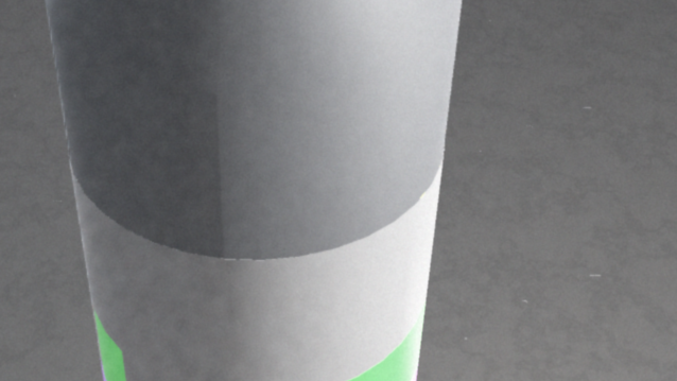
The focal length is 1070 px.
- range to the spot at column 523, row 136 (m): 1.301
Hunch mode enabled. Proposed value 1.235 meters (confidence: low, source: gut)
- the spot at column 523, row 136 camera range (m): 1.301
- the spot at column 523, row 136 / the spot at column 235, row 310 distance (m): 1.133
